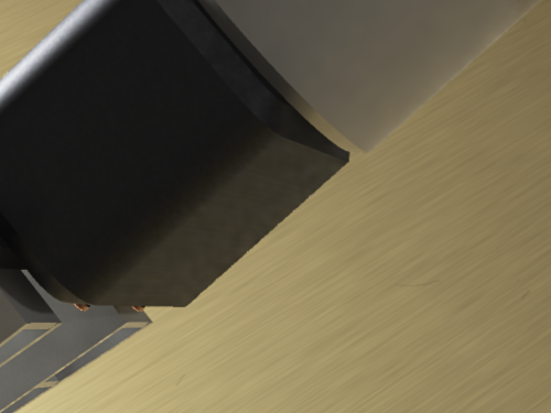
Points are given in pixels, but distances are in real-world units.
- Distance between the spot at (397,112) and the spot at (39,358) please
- I get 10.5 cm.
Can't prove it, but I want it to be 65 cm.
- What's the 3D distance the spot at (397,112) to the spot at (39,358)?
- Just about 10.5 cm.
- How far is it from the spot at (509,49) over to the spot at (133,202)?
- approx 76.1 cm
